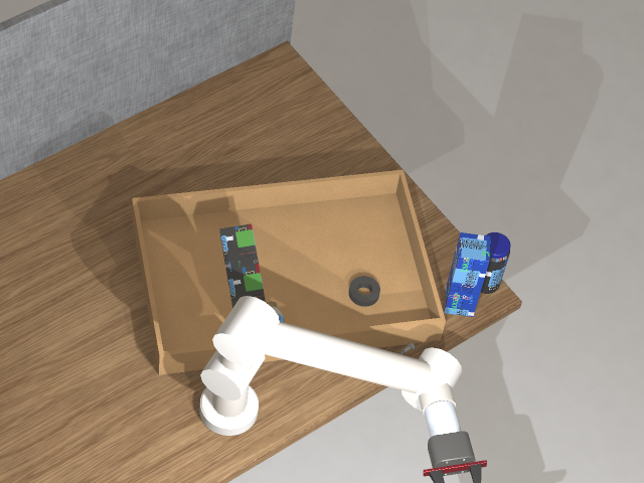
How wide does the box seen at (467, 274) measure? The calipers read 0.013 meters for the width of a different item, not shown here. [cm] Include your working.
Depth ≈ 377.0 cm
Edges: (451, 270), (483, 278)
Size in the image = √((483 - 451)² + (278 - 270)²) = 33 px
Focal length ≈ 1820 px
Actual size = depth · size in the image / focal length = 377.0 · 33 / 1820 = 6.8 cm
